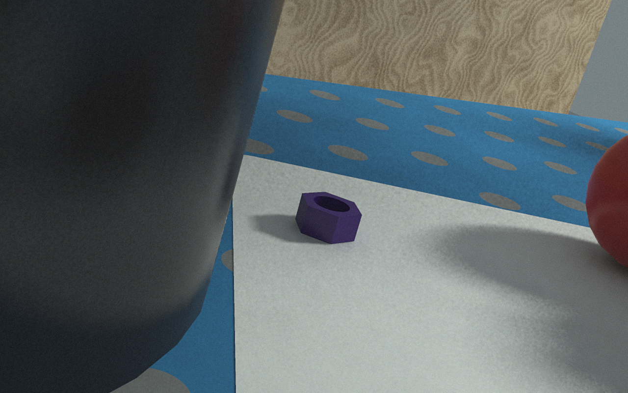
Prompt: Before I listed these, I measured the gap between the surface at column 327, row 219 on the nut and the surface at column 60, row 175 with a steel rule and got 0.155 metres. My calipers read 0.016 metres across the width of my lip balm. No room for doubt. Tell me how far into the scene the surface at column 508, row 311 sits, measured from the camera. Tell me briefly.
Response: The camera is 0.265 metres from the surface at column 508, row 311.

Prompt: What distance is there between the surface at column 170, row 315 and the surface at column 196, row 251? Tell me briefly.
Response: I get 0.017 metres.

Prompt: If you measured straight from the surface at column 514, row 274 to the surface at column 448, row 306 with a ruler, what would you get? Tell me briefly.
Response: Straight line: 0.056 metres.

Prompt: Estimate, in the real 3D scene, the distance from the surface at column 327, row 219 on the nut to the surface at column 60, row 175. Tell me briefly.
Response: Using the given value, 0.155 metres.

